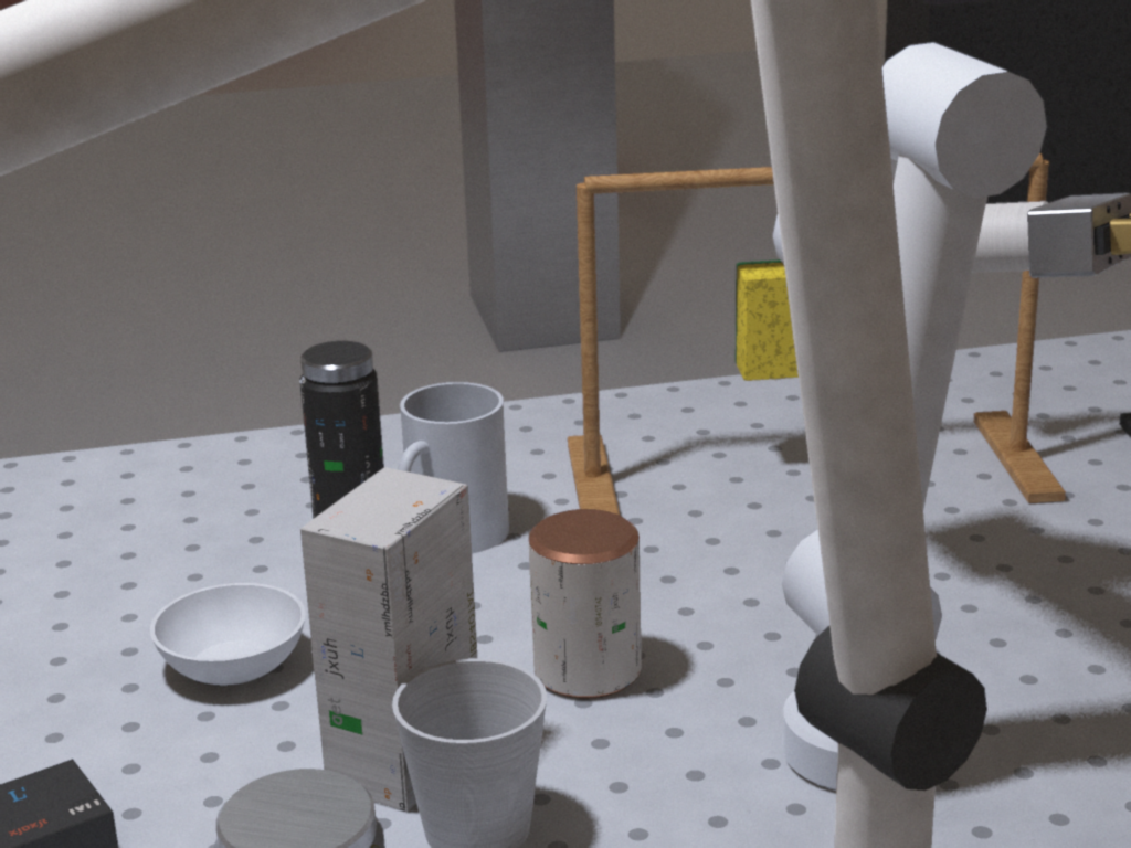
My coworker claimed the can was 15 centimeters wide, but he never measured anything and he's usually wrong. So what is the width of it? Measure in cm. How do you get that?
Distance ≈ 125.1 cm
Opposite edges: (531, 605), (639, 602)
Apparent size = √((639 − 531)² + (605 − 602)²) = 108 px
Focal length ≈ 1880 px
Real size = distance × apparent size ÷ focal length = 125.1 × 108 ÷ 1880 = 7.2 cm
